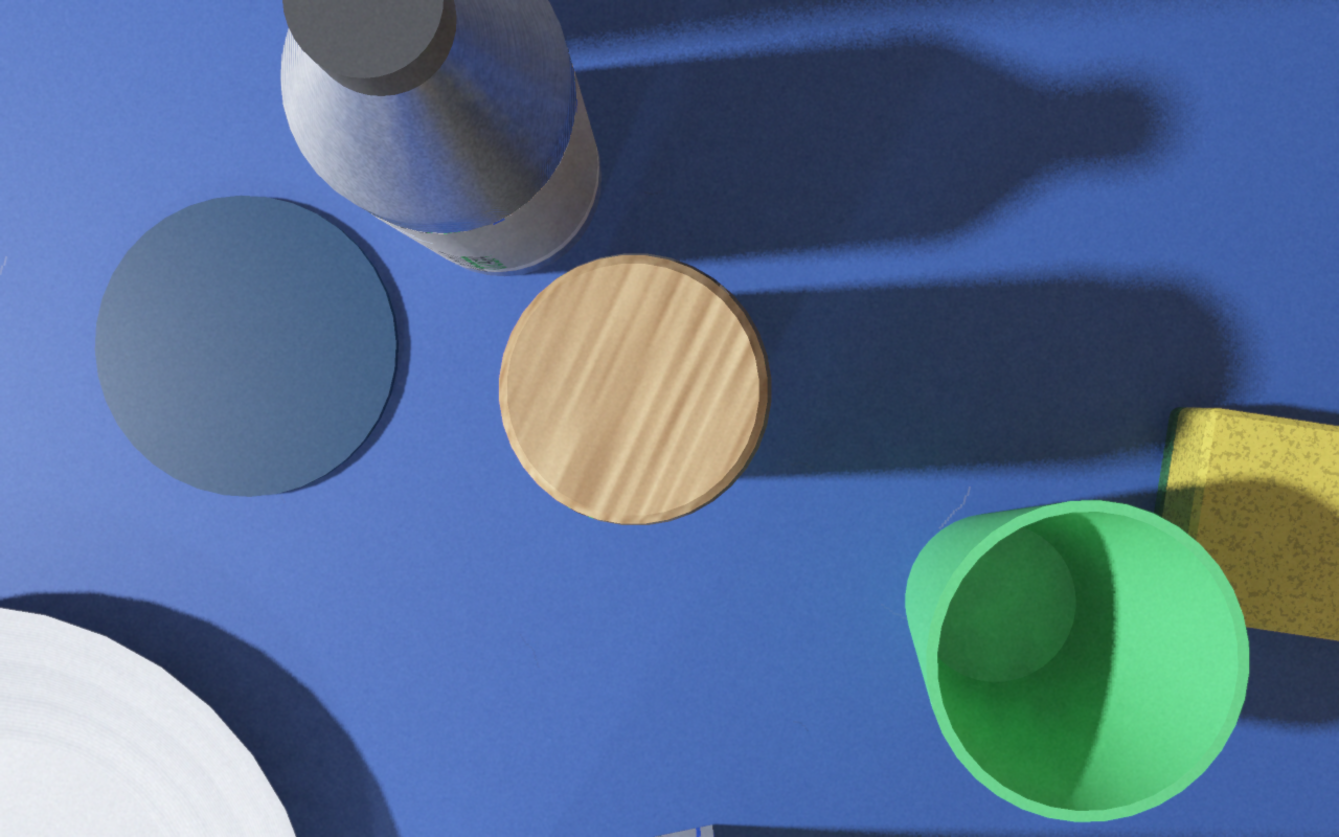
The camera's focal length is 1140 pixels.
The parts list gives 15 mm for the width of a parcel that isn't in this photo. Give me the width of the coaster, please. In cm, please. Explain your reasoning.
Distance ≈ 38.7 cm
Opposite edges: (95, 346), (398, 346)
Apparent size = 398 − 95 = 303 px
True size = distance × apparent size / focal length = 38.7 × 303 / 1140 = 10.3 cm
